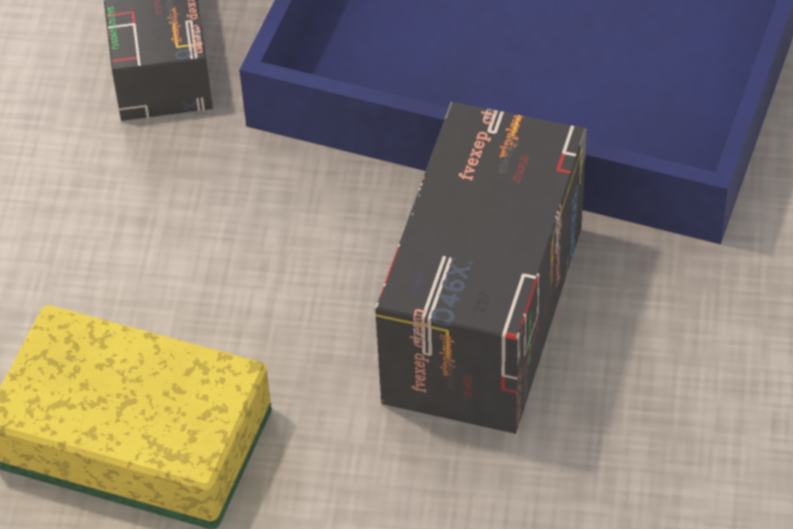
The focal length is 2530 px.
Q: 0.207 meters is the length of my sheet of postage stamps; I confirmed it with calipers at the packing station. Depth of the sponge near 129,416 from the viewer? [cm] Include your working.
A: Real span ≈ 11.0 cm
Edges: (4, 379), (253, 450)
Apparent span = √((253 − 4)² + (450 − 379)²) = 259 px
Distance = focal length × real span / apparent span = 2530 × 11.0 / 259 = 107.5 cm
